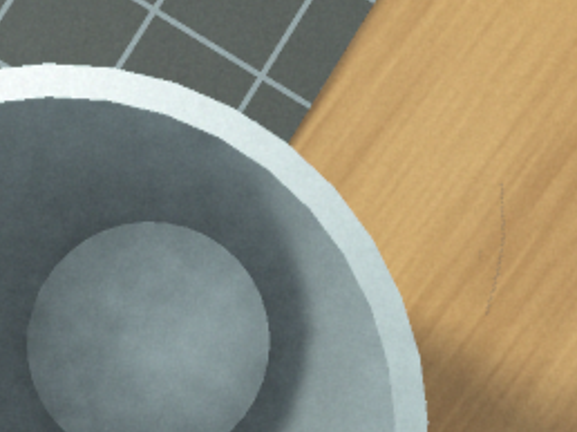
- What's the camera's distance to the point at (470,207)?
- Roughly 199 millimetres.
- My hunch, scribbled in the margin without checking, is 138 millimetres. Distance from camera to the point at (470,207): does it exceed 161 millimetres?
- Yes
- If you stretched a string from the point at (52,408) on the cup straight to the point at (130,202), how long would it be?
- Roughly 44 millimetres in a straight line.
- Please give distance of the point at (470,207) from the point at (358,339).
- 91 millimetres
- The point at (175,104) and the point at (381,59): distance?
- Close to 102 millimetres.
